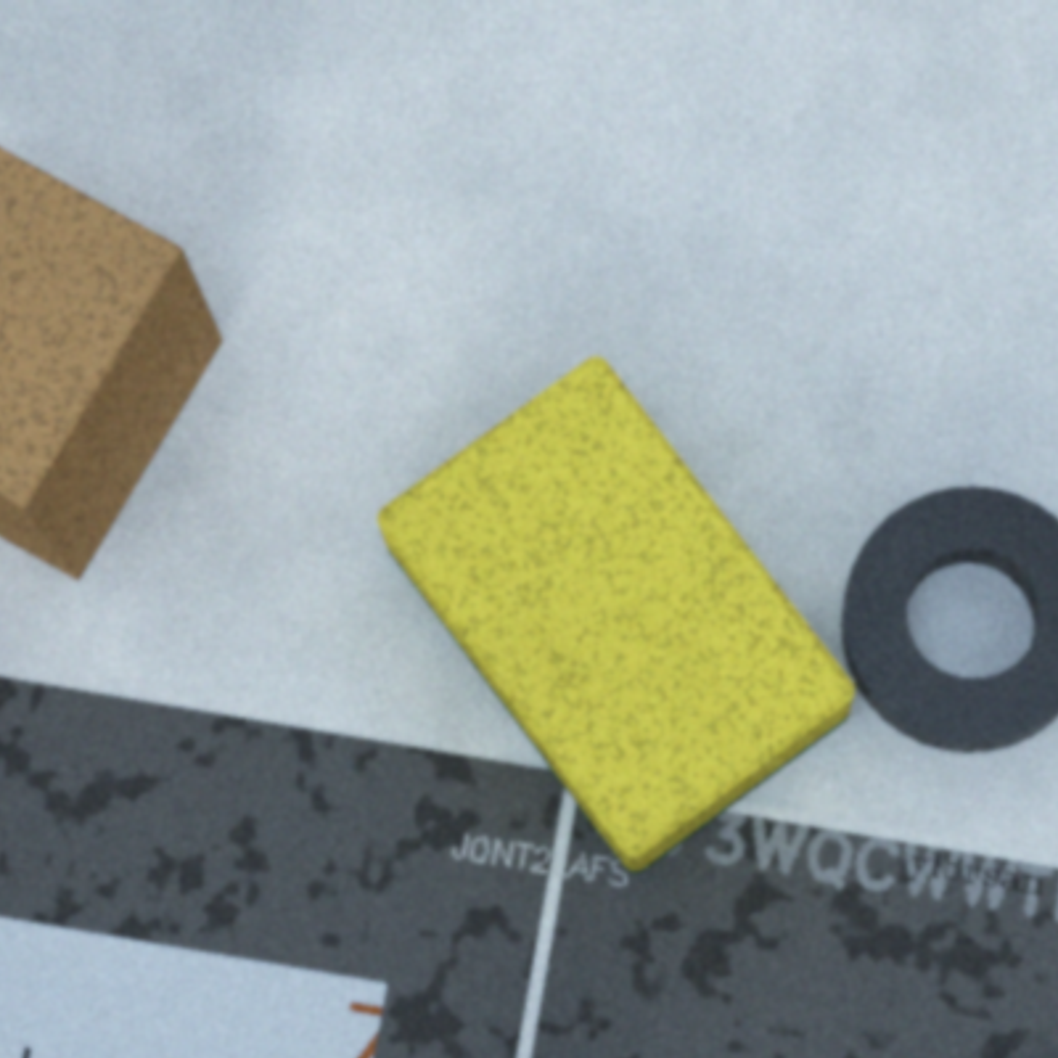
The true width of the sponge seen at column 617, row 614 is 69mm.
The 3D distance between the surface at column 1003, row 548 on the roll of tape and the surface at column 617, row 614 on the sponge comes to 97mm.
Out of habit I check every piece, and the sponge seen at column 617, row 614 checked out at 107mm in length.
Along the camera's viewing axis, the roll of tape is 1050mm out.
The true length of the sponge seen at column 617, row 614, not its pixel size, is 107mm.
